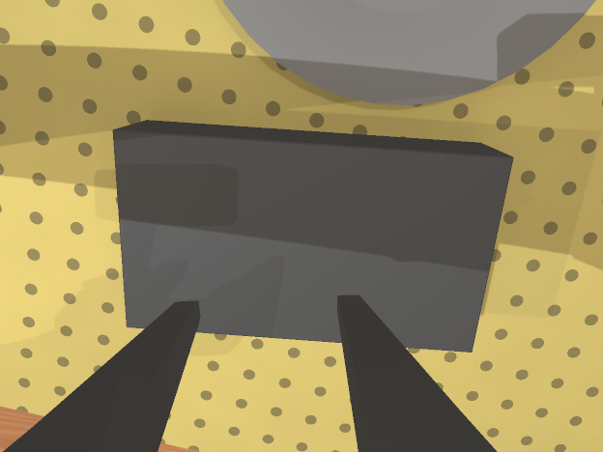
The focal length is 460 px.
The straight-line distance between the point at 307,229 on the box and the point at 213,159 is 6.1 cm.
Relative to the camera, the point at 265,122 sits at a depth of 27.7 cm.
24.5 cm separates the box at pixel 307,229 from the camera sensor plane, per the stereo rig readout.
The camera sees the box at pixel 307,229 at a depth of 24.5 cm.
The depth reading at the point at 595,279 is 30.3 cm.
